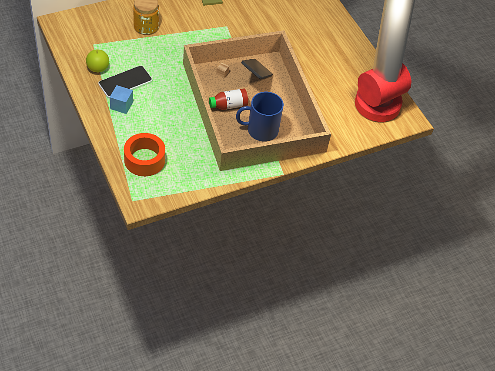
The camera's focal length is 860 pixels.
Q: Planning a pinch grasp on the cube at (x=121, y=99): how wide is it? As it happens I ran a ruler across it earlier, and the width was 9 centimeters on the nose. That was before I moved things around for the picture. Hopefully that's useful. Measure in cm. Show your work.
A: True span = 9.0 cm (given)
No estimate is needed, so the answer is 9.0 cm.
